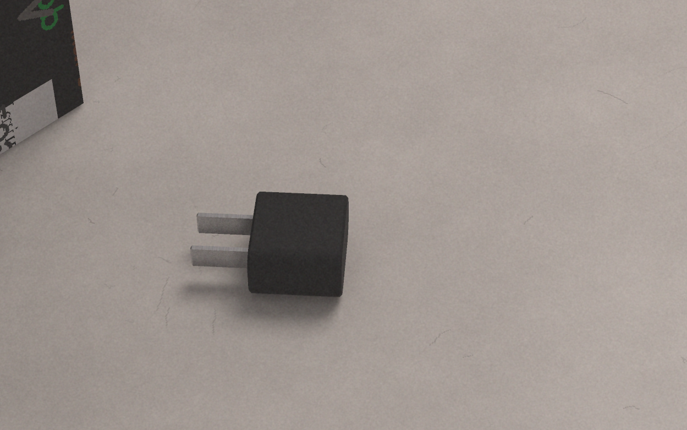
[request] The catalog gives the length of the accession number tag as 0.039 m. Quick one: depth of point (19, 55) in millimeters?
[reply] About 484 millimeters.
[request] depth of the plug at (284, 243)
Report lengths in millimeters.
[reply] Roughly 449 millimeters.
